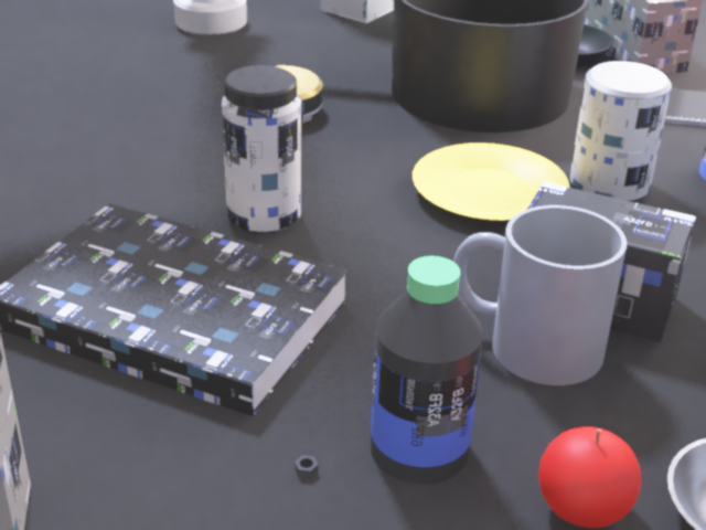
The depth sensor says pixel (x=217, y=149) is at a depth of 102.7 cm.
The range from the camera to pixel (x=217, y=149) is 102.7 cm.
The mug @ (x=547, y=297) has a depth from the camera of 70.5 cm.
